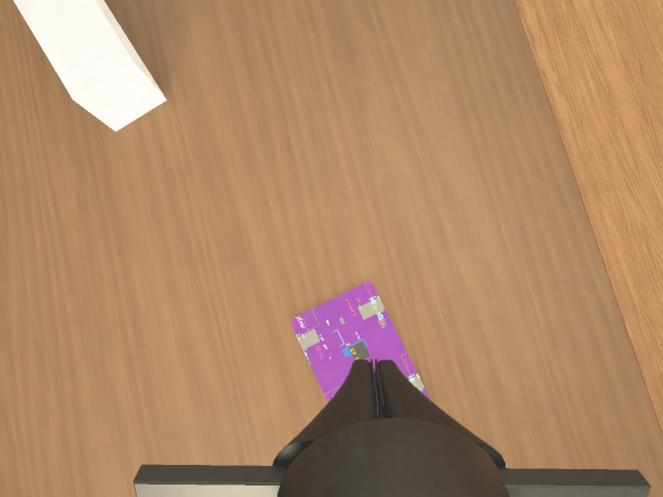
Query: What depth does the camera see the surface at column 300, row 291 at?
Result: 26.1 cm
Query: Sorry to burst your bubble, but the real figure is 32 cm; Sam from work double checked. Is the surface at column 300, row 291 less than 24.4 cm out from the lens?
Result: no
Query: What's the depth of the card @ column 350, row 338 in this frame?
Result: 31.4 cm
